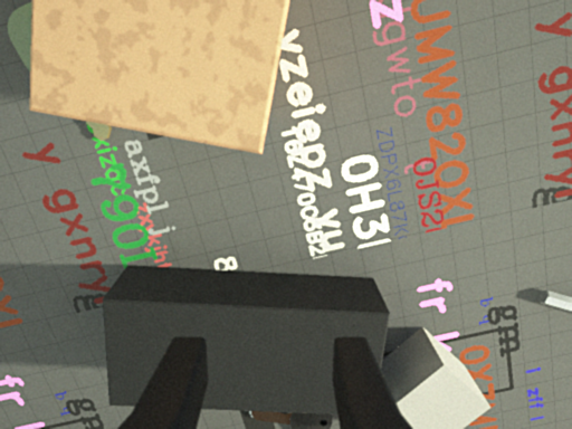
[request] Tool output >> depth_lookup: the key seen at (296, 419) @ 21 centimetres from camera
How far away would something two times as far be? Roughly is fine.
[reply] 42 centimetres
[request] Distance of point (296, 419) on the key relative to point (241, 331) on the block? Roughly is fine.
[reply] About 7 centimetres
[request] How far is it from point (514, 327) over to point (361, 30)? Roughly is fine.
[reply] About 14 centimetres
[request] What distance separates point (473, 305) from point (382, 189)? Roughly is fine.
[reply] About 7 centimetres
